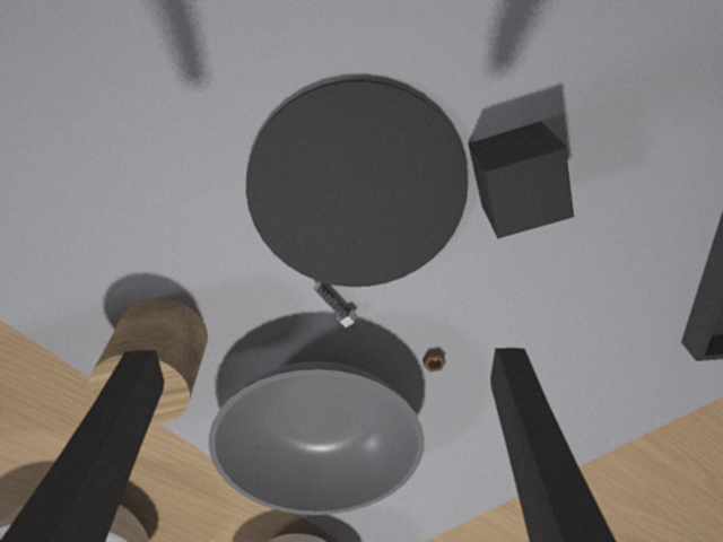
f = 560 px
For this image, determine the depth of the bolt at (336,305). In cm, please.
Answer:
roughly 24.7 cm
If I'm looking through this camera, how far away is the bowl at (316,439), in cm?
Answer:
roughly 29.6 cm
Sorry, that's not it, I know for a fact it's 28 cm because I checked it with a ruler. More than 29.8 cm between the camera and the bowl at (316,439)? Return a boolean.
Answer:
false
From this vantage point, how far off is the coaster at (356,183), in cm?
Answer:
roughly 20.6 cm
